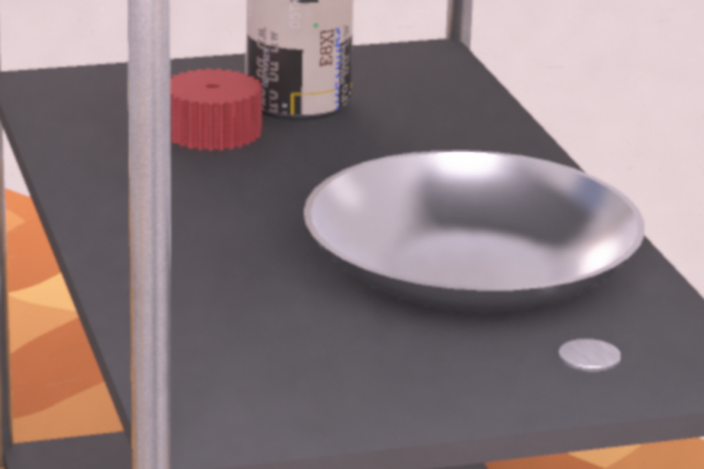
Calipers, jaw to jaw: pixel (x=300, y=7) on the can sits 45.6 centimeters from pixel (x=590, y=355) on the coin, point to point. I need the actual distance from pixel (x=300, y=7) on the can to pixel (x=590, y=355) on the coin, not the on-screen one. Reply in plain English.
Going straight from pixel (x=300, y=7) on the can to pixel (x=590, y=355) on the coin covers 45.6 centimeters.

